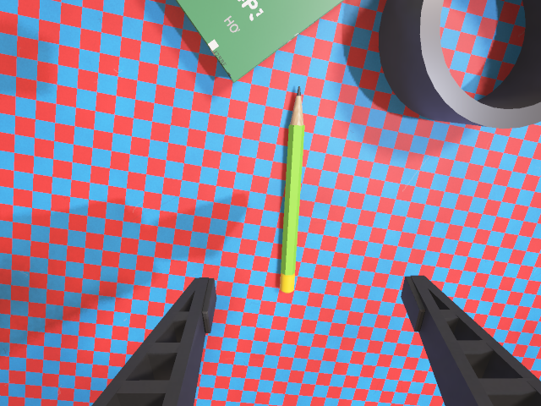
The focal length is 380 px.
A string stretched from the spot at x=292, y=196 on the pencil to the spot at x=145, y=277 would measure 10.2 cm.
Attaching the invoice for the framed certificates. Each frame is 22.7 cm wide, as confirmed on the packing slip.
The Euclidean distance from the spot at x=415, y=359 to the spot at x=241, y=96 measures 21.3 cm.
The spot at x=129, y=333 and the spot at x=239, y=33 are 18.8 cm apart.
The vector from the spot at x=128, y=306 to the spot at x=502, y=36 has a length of 26.9 cm.
